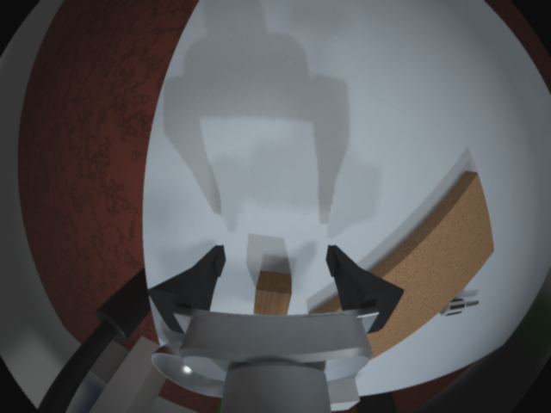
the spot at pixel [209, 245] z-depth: 19 cm.
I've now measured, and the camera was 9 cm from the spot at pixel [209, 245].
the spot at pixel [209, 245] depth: 9 cm.
